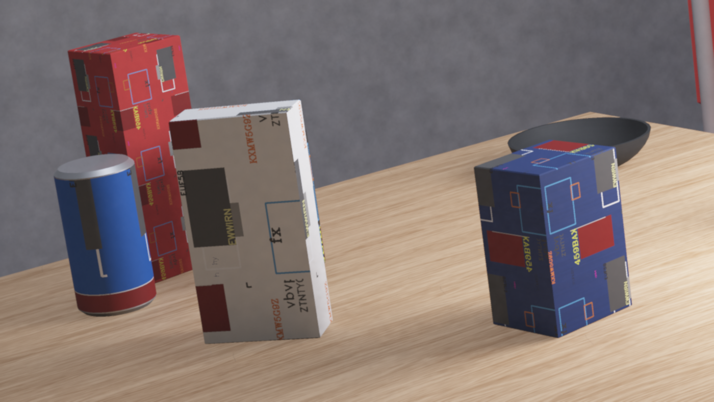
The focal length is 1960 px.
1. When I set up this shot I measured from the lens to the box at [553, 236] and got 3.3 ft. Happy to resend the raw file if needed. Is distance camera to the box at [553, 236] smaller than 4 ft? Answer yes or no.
Yes.
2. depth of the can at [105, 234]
Roughly 3.8 ft.
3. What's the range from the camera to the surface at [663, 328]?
Roughly 3.3 ft.
